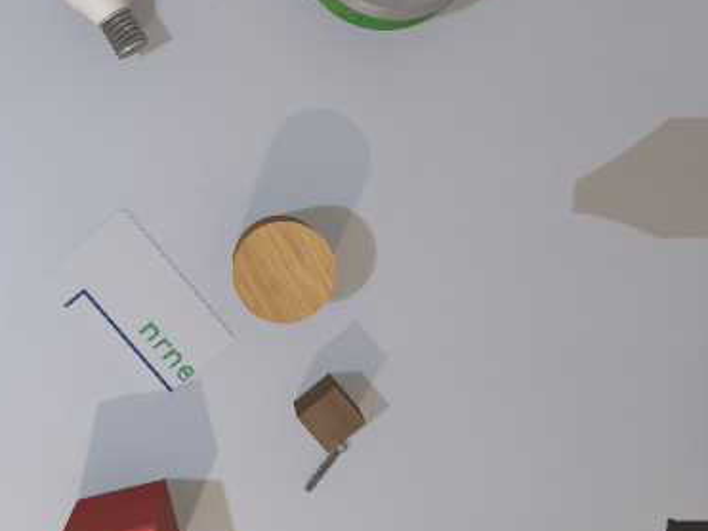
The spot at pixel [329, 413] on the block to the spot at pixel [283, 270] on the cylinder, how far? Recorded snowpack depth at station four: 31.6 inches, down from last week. 3 inches
